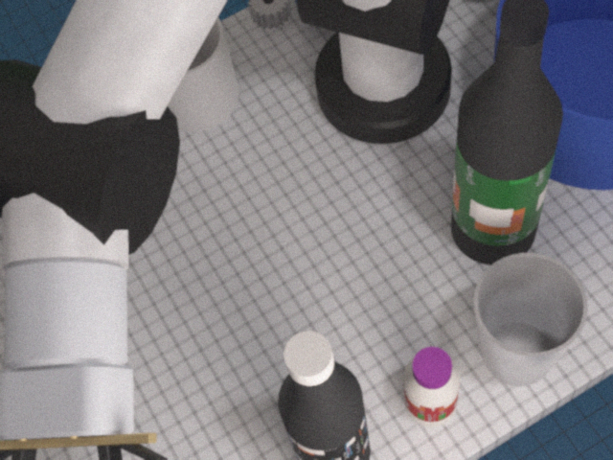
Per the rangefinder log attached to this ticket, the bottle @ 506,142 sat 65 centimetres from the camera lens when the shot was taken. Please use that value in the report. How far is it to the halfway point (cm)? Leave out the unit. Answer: 32.5
